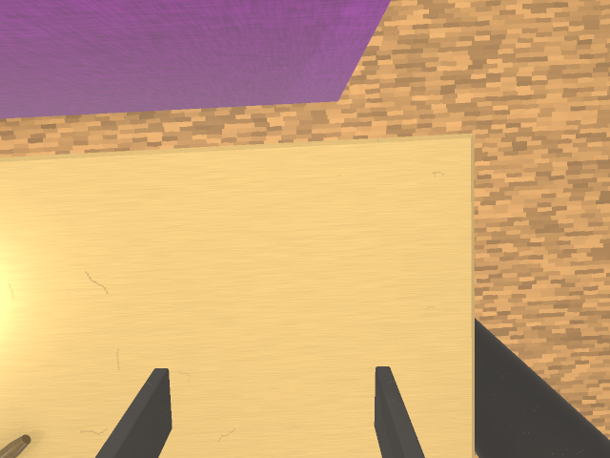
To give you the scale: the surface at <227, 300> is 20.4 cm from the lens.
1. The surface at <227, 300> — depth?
20.4 cm
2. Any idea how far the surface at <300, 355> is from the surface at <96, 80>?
Approximately 62.8 cm
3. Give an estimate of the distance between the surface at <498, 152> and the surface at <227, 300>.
Approximately 101.2 cm
